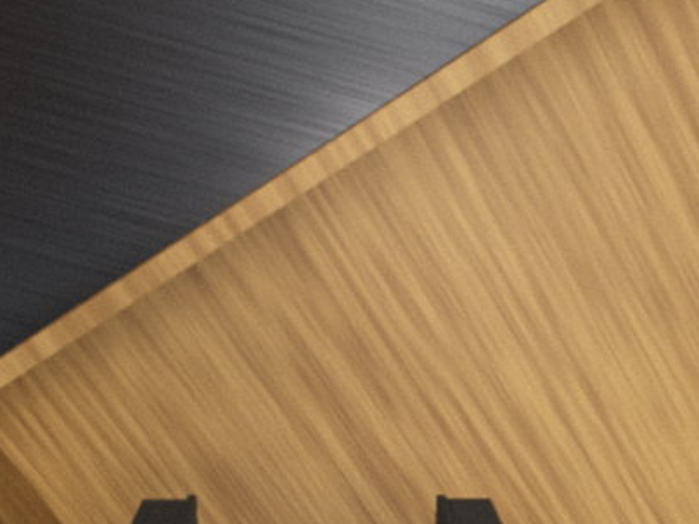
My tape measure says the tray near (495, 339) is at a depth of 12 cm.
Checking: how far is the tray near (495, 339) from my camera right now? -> The depth of the tray near (495, 339) is 12 cm.
